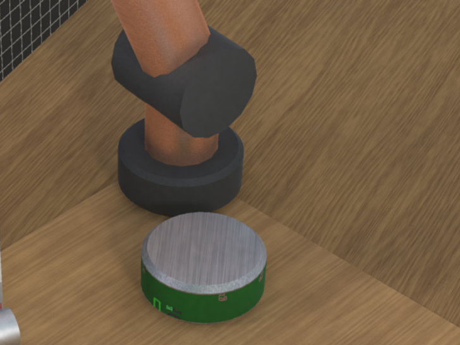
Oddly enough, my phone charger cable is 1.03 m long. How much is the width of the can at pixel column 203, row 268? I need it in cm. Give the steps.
Distance ≈ 110.1 cm
Edge pixels: (141, 268), (265, 268)
Size in pixels = 265 - 141 = 124 px
Focal length ≈ 1650 px
Actual size = distance * size in pixels / focal length = 110.1 * 124 / 1650 = 8.3 cm
